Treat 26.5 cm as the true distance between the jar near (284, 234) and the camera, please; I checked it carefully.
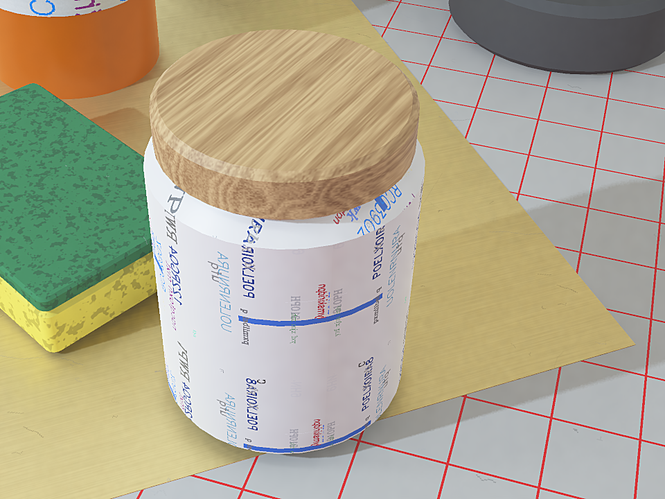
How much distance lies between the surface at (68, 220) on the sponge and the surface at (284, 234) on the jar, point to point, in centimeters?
Around 13.4 centimetres.

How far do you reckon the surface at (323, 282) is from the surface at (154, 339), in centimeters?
Around 11.2 centimetres.

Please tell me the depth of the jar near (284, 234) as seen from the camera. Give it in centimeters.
26.5 centimetres.

